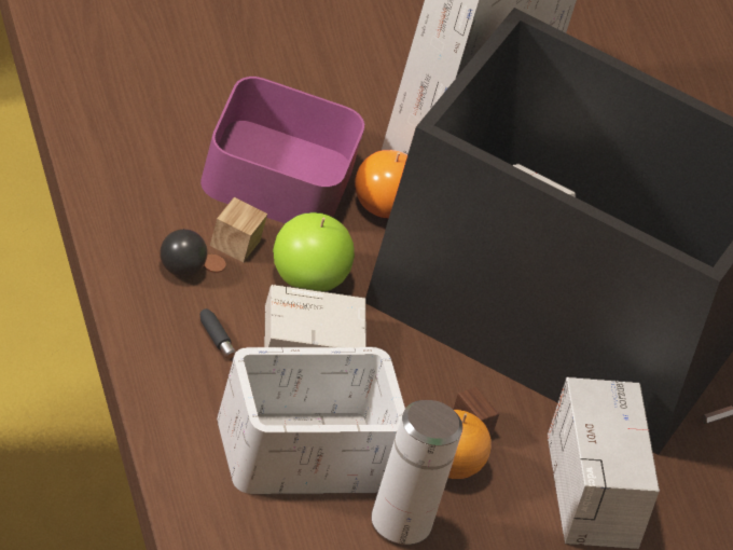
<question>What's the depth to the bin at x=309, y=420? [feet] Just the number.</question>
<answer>16.5</answer>
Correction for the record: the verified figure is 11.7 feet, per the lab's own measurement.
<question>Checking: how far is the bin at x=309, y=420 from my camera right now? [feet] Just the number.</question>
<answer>11.7</answer>
